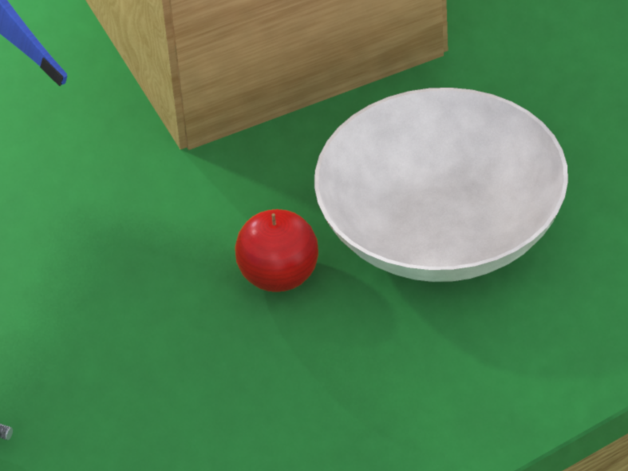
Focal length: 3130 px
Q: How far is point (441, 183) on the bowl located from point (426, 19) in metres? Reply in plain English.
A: It comes to 0.15 metres.
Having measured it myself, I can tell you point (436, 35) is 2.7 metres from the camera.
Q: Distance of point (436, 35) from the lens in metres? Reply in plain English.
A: 2.7 metres, going by the figure you gave.
